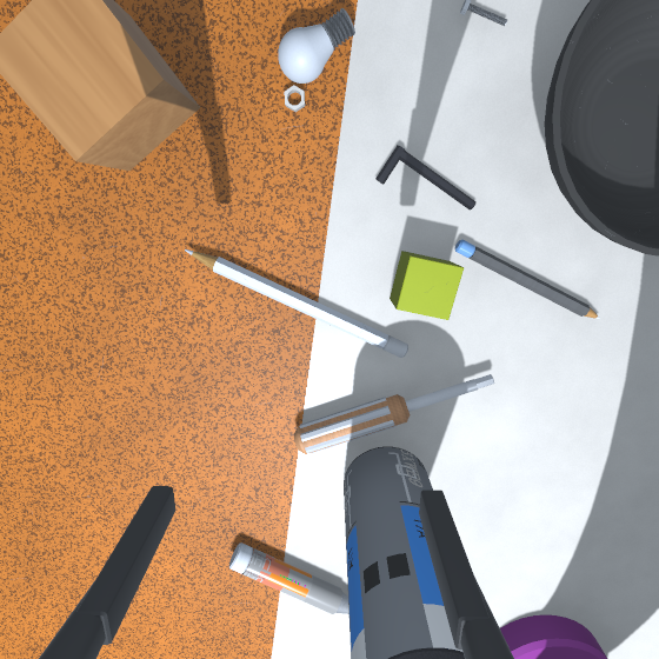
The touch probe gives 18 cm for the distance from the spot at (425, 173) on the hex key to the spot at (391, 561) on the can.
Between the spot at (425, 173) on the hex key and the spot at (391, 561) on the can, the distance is 18 cm.
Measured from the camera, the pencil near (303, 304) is 23.2 cm away.
